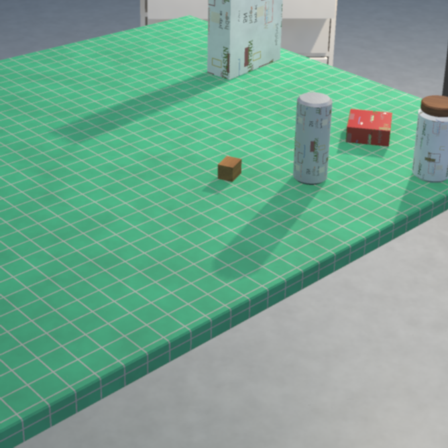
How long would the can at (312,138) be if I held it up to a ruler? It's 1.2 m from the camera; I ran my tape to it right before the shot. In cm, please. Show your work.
Depth = 120.0 cm (from the question)
Edges: (310, 184), (315, 93)
Apparent span = sqrt((315 - 310)**2 + (184 - 93)**2) = 91 px
Focal length ~ 930 px
True span = depth * apparent span / focal length = 120.0 * 91 / 930 = 11.7 cm
